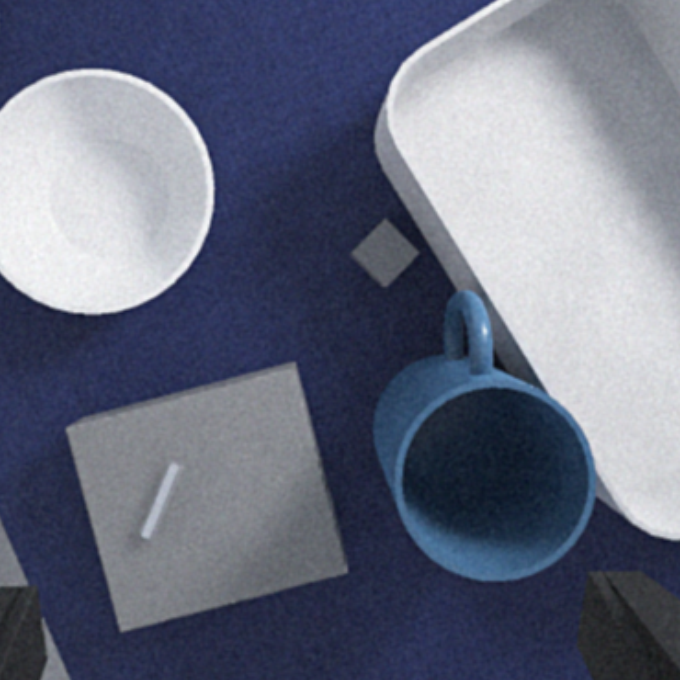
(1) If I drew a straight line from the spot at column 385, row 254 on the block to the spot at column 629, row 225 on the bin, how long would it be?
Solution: Approximately 5.5 inches
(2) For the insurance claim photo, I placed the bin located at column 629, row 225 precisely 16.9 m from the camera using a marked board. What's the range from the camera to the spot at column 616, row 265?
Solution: Approximately 16.9 inches
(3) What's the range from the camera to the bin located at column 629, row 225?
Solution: I think there's been a mix-up: it looks like 16.9 inches, not 16.9 m.
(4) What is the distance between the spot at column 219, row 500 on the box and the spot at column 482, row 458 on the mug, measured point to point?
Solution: Approximately 5.7 inches
